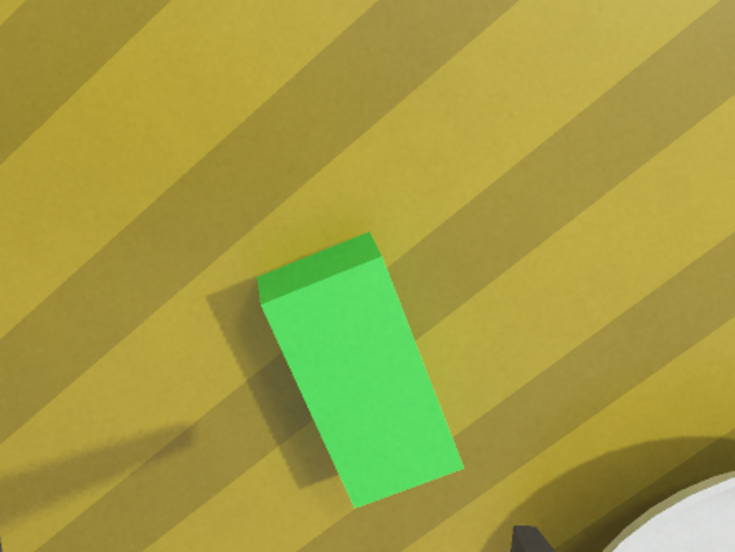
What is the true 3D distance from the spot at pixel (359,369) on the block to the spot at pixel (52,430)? Approx. 3.5 inches.
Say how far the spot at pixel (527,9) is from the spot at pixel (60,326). Approx. 5.5 inches.
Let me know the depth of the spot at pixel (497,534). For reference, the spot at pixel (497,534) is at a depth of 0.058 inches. I think there's been a mix-up: it looks like 11.1 inches, not 0.058 inches.
